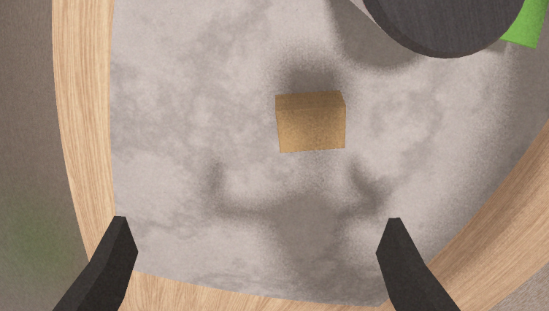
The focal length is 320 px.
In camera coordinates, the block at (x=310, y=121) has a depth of 21.9 cm.
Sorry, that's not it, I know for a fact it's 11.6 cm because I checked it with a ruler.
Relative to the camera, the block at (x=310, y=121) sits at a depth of 11.6 cm.
